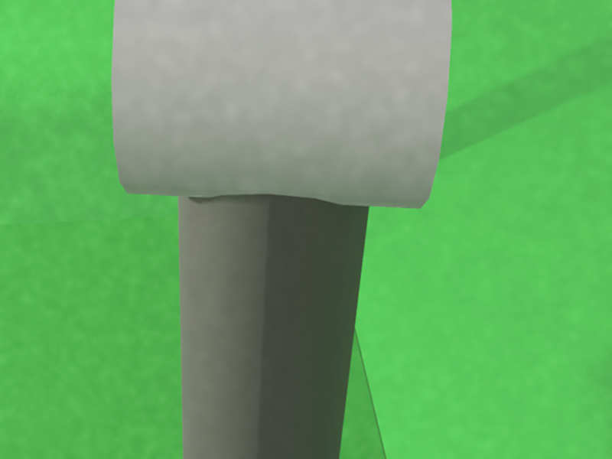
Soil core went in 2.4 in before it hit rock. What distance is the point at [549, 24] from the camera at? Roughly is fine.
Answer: around 105 in
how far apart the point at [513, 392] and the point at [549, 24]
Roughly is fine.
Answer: around 47 in
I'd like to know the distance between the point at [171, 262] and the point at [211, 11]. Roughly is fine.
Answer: around 28 in
